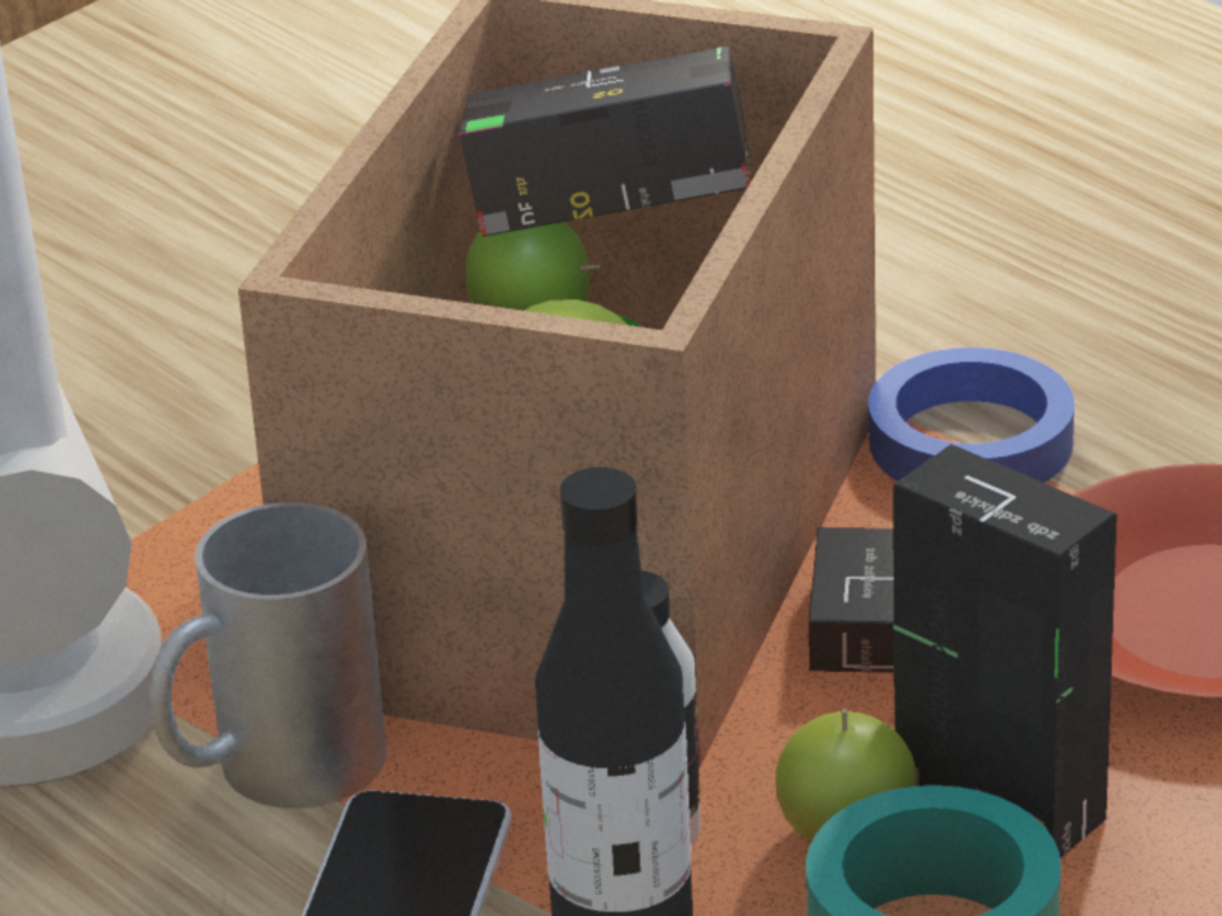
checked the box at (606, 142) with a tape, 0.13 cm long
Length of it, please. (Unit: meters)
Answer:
It looks closer to 0.13 metres, so I'd double-check that 0.13 cm.
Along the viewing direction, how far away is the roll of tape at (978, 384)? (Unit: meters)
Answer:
2.05 metres, roughly.
